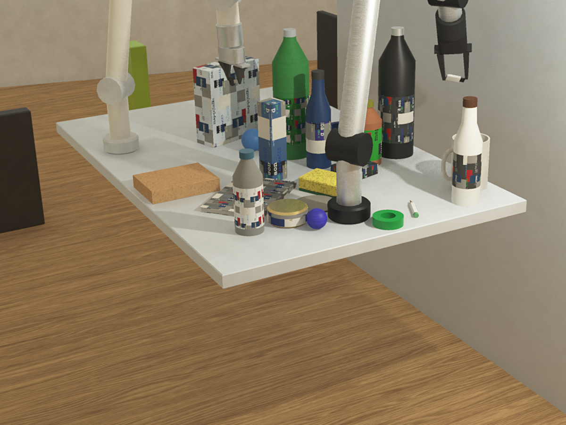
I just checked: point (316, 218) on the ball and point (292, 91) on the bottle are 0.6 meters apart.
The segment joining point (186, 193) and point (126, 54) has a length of 0.56 meters.
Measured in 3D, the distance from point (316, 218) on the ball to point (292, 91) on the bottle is 0.6 meters.
